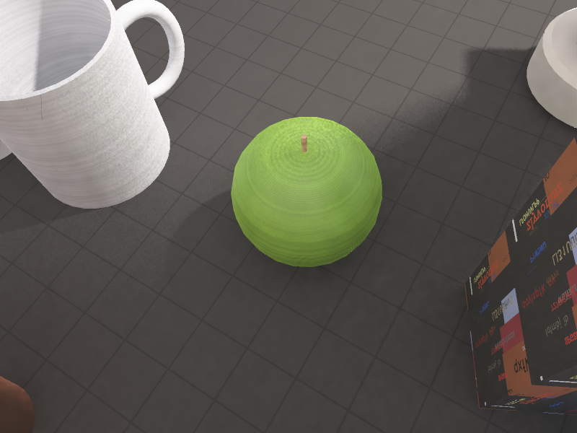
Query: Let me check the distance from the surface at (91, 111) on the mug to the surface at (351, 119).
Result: 17 cm
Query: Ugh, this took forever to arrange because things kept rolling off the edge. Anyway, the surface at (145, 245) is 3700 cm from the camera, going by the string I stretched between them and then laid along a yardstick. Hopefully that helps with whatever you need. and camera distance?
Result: I think there's been a mix-up: it looks like 28.8 cm, not 3700 cm.
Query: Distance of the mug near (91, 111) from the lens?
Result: 24 cm
